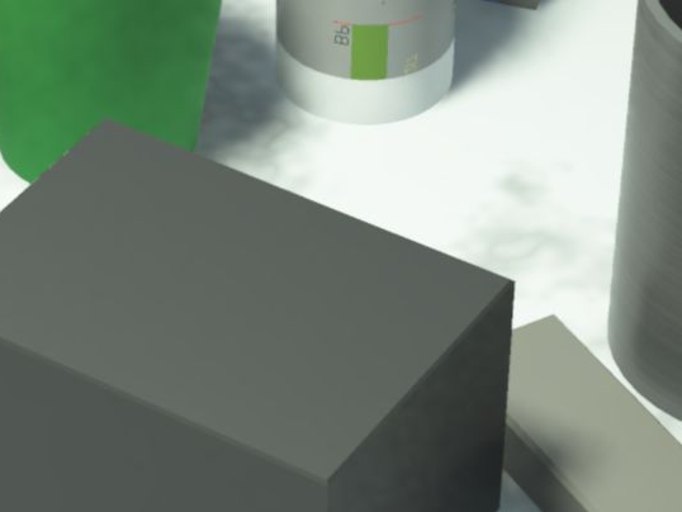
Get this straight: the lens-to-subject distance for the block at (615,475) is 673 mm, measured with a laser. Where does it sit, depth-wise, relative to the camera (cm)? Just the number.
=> 67.3
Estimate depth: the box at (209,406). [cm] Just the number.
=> 61.7
